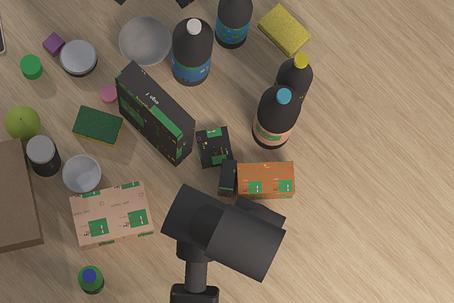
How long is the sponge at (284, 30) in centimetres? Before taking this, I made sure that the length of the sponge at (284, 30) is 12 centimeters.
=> 12 centimeters.
